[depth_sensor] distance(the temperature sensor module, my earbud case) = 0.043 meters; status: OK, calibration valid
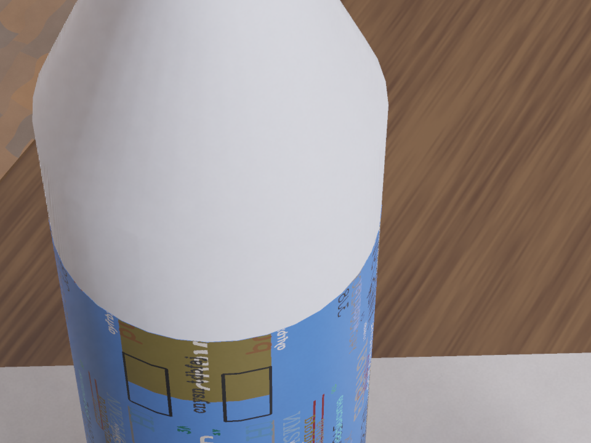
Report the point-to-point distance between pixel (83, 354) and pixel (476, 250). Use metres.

As the crow flies, pixel (83, 354) to pixel (476, 250) is 0.197 meters.

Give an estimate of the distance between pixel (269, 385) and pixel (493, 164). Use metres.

From pixel (269, 385) to pixel (493, 164) it is 0.221 meters.

